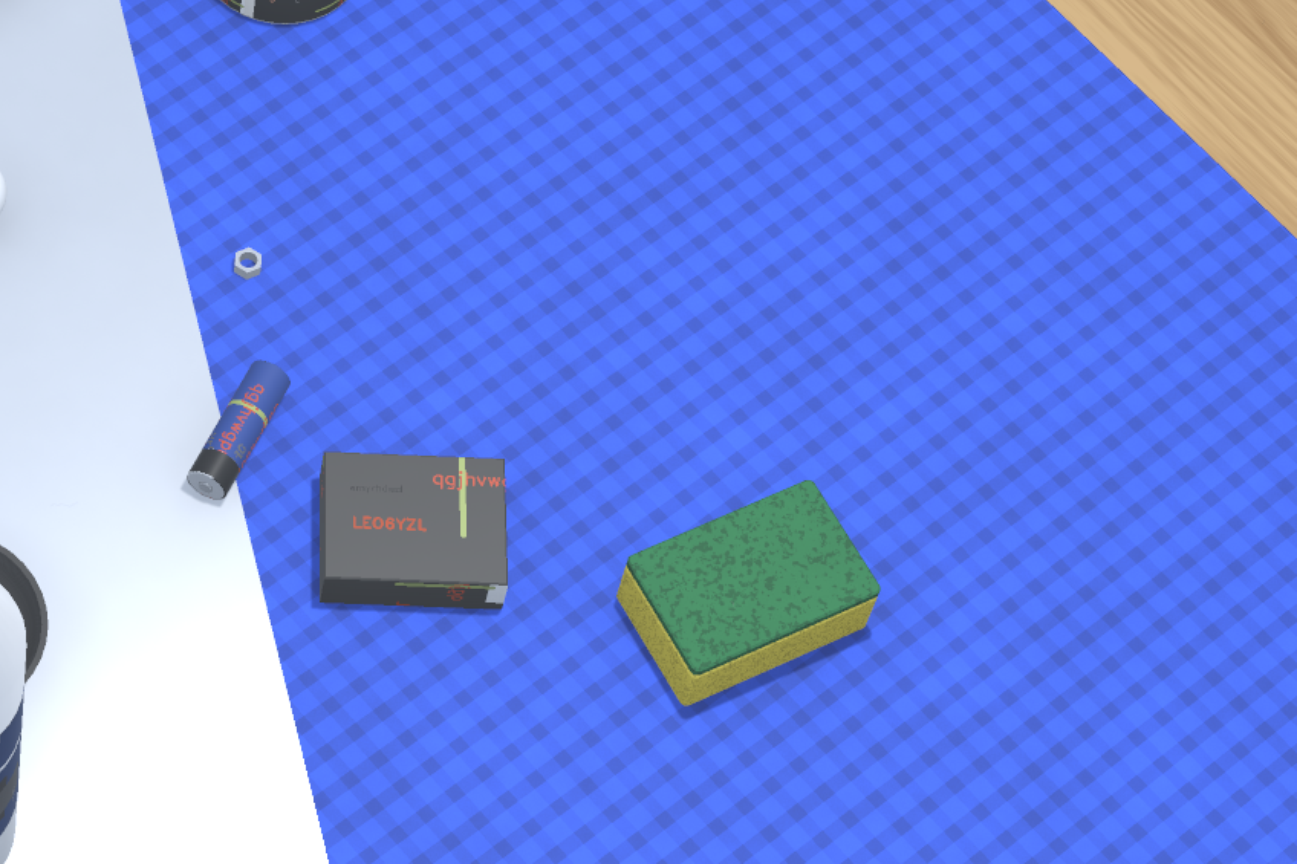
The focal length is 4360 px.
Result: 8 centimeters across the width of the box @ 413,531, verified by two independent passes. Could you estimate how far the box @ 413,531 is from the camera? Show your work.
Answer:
Real size = 8.0 cm (your figure)
Endpoints: (319, 527), (504, 534)
Apparent size = √((504 − 319)² + (534 − 527)²) = 185 px
Distance from the camera = focal length × real size / apparent size = 4360 × 8.0 / 185 = 188.5 cm
